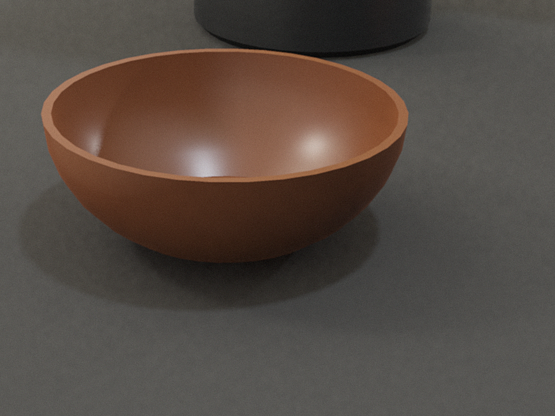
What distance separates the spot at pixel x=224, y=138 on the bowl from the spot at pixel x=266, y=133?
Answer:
Around 15mm.
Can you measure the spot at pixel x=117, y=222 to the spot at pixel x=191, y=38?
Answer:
Around 236mm.
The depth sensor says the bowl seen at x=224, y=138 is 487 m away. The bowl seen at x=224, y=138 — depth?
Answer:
About 487mm, going by the photo. Is 487 m a typo?
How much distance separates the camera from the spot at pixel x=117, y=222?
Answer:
Around 410mm.
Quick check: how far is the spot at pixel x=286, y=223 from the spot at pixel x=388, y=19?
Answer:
Around 232mm.
